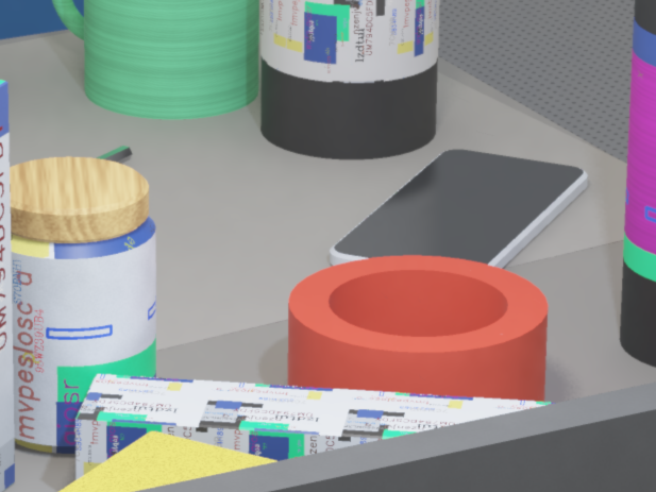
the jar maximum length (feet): 0.3
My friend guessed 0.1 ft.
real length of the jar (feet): 0.3
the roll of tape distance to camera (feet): 6.1
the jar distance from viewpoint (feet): 5.7
